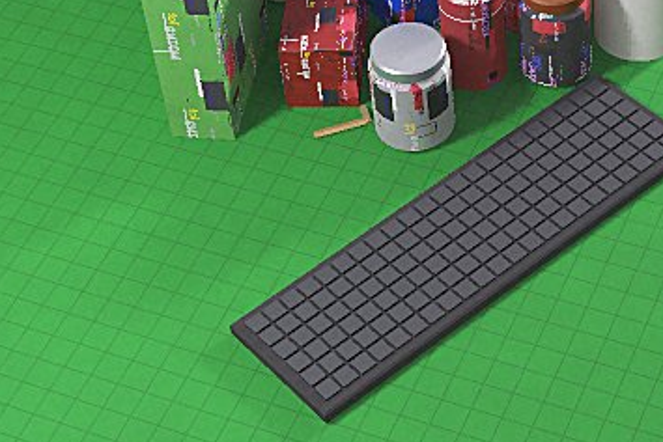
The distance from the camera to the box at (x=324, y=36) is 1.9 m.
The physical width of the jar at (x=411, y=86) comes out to 0.07 m.
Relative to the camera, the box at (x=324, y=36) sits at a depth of 1.9 m.
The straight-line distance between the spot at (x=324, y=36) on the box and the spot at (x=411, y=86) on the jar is 0.12 m.
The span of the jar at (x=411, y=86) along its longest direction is 0.12 m.
